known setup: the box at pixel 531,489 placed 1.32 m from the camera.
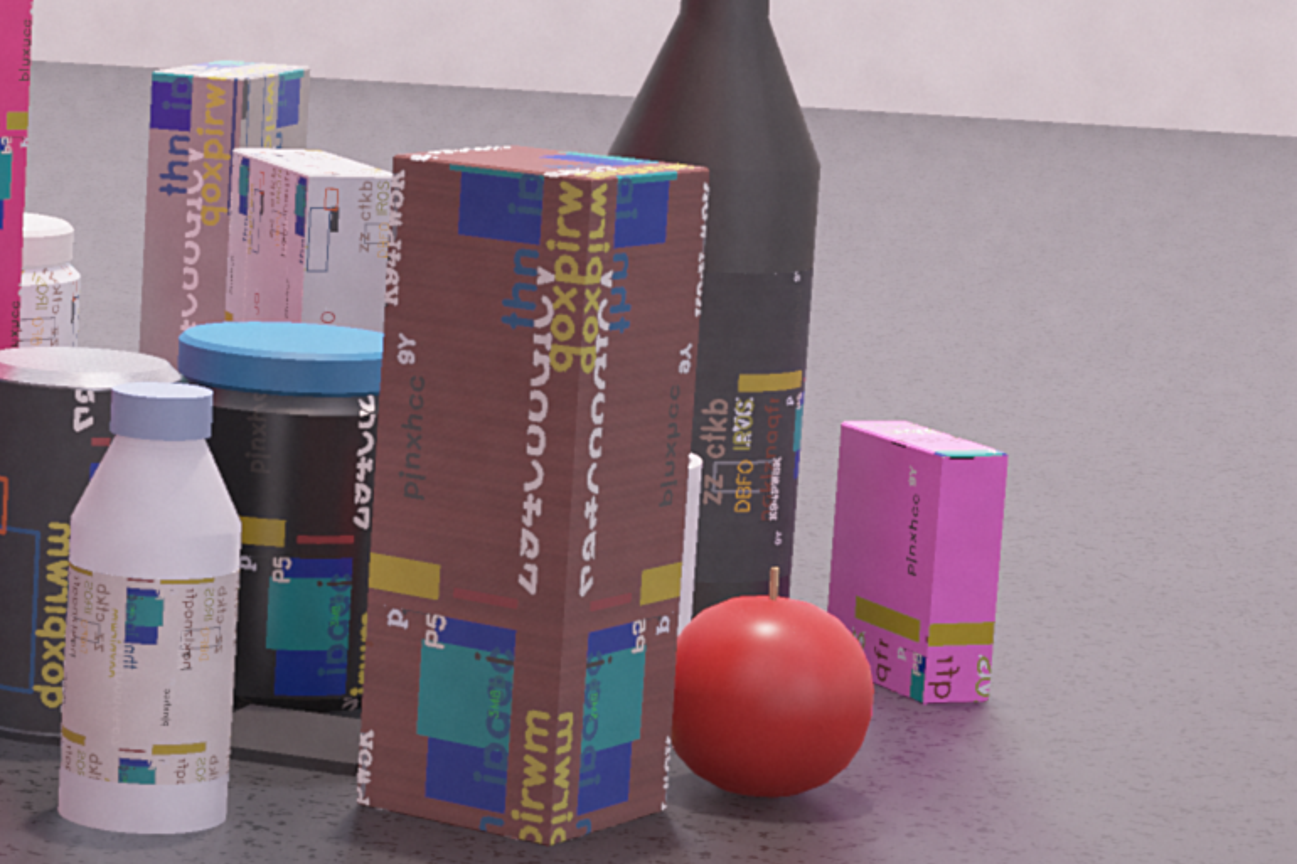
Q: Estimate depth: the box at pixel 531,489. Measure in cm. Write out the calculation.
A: Depth ≈ 132.0 cm (from the question)
So the depth is 132.0 cm.
